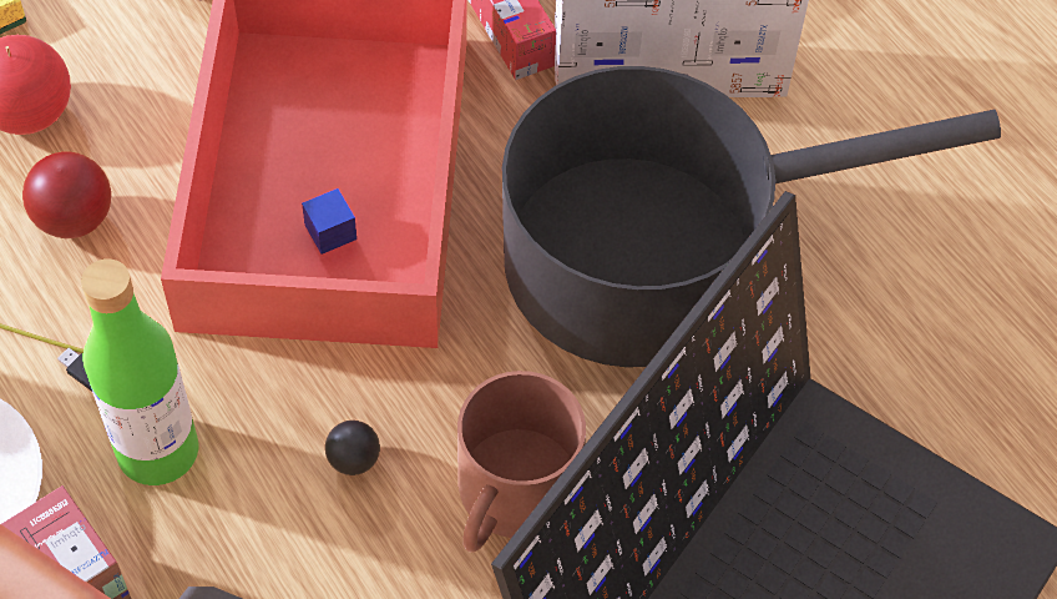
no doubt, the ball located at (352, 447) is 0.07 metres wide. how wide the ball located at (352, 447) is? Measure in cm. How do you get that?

True size = 7.0 cm, as given
Answer: 7.0 cm
